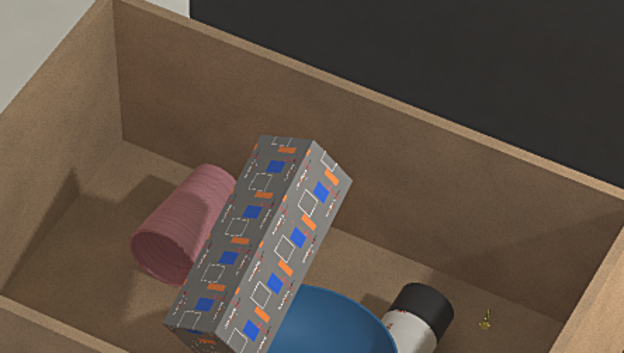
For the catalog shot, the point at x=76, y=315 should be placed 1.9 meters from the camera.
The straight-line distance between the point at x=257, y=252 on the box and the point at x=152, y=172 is 0.4 meters.
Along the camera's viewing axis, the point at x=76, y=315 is 2.5 meters out.
